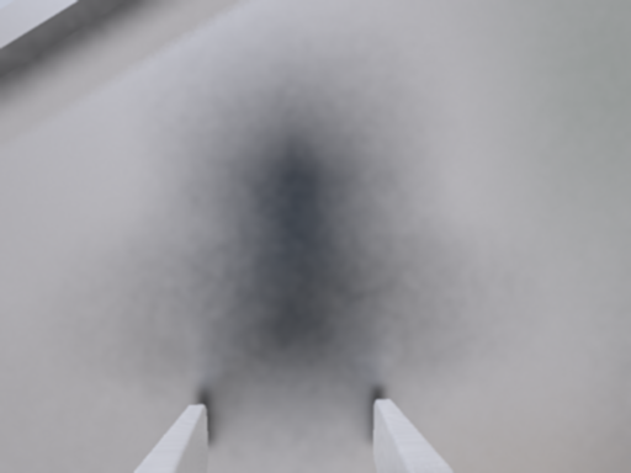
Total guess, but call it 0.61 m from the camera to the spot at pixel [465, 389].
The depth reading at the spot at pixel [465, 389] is 0.1 m.
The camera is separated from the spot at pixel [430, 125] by 0.091 m.
